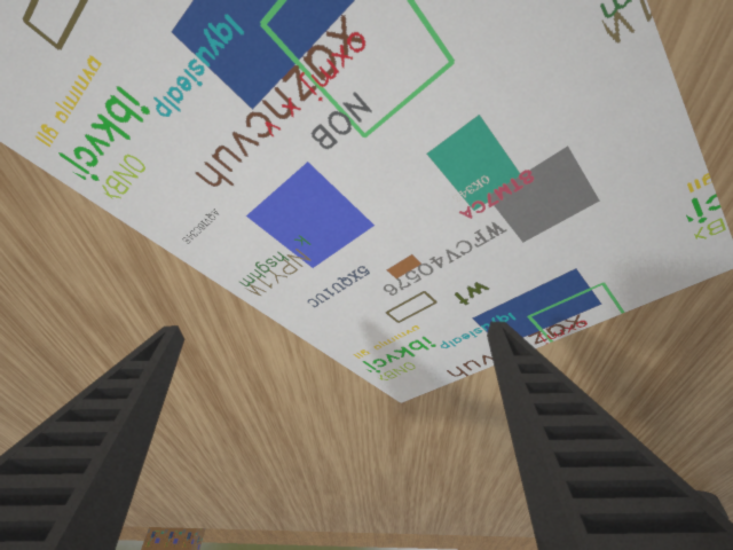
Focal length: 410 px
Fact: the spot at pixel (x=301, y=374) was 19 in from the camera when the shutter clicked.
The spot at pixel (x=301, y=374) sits 19 in from the camera.
